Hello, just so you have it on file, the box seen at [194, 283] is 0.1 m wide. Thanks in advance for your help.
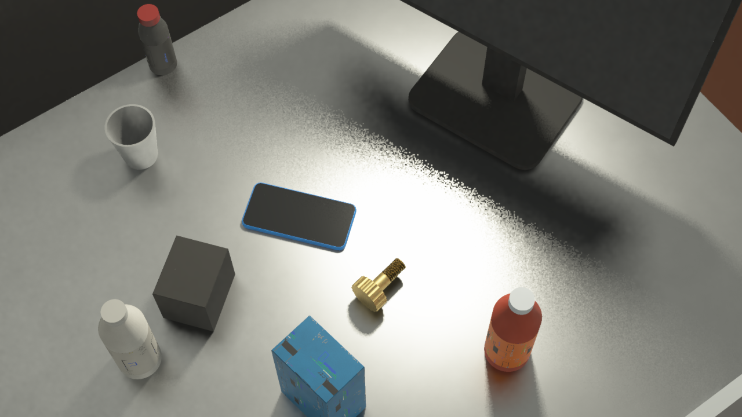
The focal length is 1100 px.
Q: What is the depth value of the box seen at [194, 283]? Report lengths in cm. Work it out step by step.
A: Actual size = 10.0 cm (your figure)
Opposite edges: (161, 270), (227, 294)
Size in the image = sqrt((227 - 161)^2 + (294 - 270)^2) = 70 px
Distance = focal length * actual size / size in the image = 1100 * 10.0 / 70 = 157.1 cm
